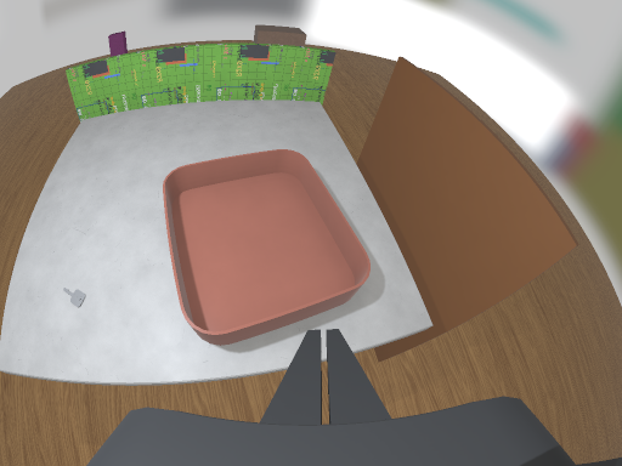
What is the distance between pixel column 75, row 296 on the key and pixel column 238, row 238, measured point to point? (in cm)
30.7
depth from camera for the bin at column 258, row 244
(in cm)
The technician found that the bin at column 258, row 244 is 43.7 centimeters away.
43.7
